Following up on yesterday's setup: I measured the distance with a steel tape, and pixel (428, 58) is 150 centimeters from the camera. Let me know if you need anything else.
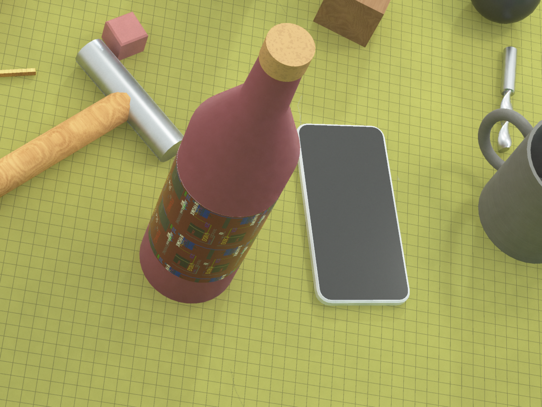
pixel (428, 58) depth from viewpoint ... 150 centimeters.
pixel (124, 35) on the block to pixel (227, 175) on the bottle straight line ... 34.3 centimeters.
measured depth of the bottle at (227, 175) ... 108.5 centimeters.
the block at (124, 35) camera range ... 137.3 centimeters.
